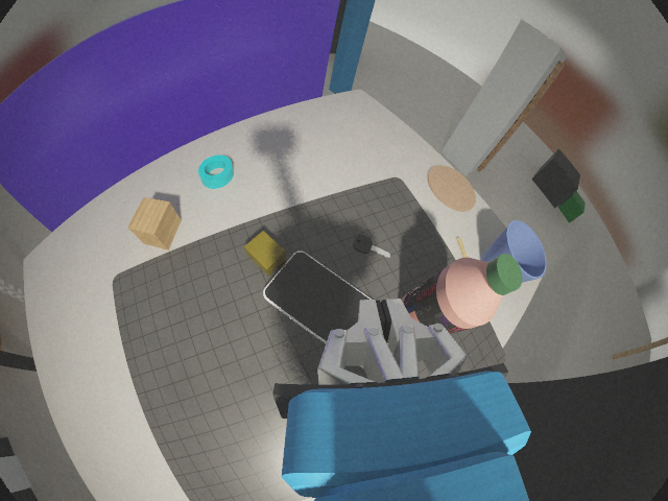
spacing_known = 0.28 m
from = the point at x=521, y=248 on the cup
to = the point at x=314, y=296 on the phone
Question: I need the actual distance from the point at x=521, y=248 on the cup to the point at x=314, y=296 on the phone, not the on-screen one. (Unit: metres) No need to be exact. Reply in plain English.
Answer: A straight line from the point at x=521, y=248 on the cup to the point at x=314, y=296 on the phone would be 0.28 m long.

